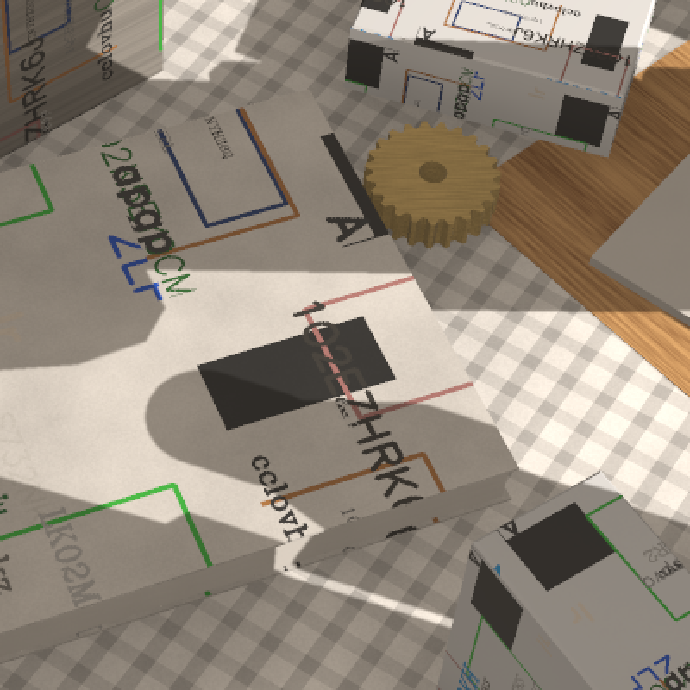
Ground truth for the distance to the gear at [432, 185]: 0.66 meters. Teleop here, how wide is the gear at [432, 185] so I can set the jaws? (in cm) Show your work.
Distance from the camera ≈ 66.0 cm (your figure)
Edge pixels: (365, 177), (497, 192)
Size in pixels = √((497 − 365)² + (192 − 177)²) = 133 px
Focal length ≈ 2150 px
True size = distance from the camera × size in pixels ÷ focal length = 66.0 × 133 ÷ 2150 = 4.1 cm
